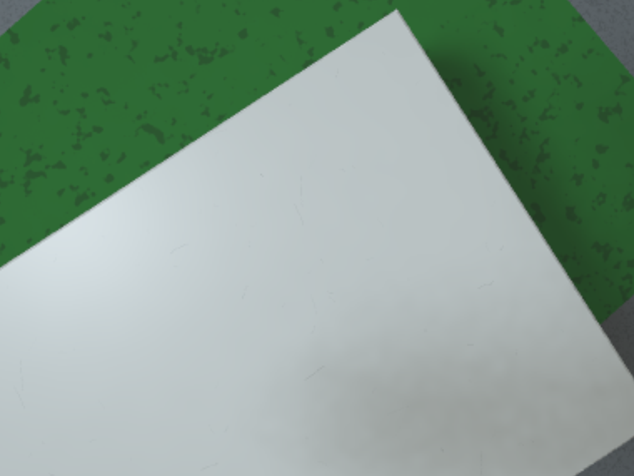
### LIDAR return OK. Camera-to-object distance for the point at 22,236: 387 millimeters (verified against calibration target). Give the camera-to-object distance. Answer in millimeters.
387

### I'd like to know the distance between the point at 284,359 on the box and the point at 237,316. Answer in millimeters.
24

